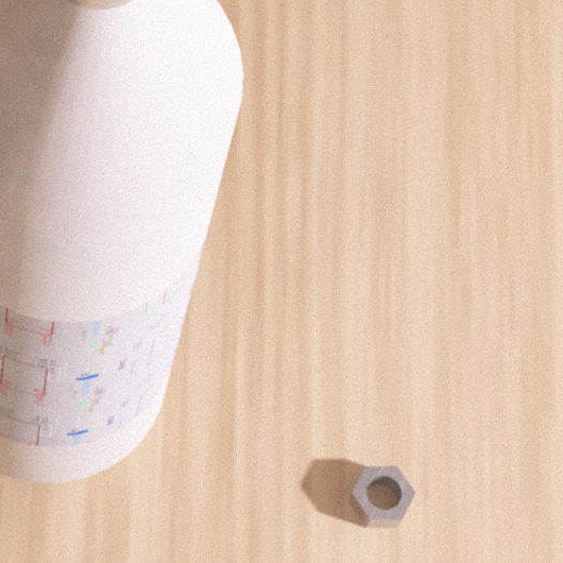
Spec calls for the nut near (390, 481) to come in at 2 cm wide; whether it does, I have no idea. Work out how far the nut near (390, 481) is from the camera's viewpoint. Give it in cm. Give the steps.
Real span ~ 1.9 cm
Endpoints: (356, 484), (406, 509)
Span in pixels = sqrt((406 - 356)**2 + (509 - 484)**2) = 56 px
Focal length ~ 2450 px
Depth = focal length * real span / span in pixels = 2450 * 1.9 / 56 = 83.1 cm
